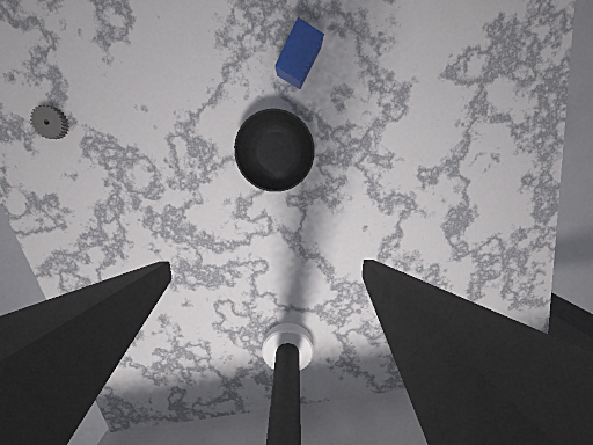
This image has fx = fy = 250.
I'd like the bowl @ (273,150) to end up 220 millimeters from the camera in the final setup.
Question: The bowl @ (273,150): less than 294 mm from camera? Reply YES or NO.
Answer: NO

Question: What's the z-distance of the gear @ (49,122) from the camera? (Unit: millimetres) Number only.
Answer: 348

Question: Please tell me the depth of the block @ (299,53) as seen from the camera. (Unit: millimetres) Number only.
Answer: 302

